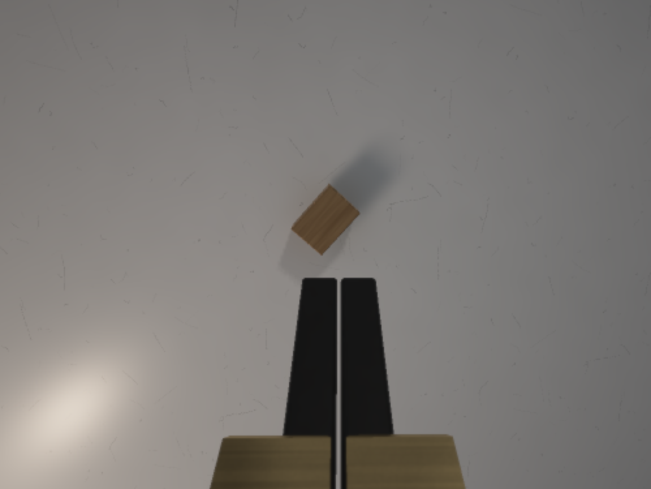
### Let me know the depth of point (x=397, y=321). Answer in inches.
about 8.7 in

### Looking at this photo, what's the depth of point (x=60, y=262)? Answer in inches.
about 8.4 in

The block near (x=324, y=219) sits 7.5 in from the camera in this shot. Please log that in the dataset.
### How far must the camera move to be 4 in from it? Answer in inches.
3.5 in

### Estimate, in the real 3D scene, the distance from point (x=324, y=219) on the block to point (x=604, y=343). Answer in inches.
about 8.1 in

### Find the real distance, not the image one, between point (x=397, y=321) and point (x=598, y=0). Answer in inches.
about 8.1 in

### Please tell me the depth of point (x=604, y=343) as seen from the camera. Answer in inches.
about 8.9 in

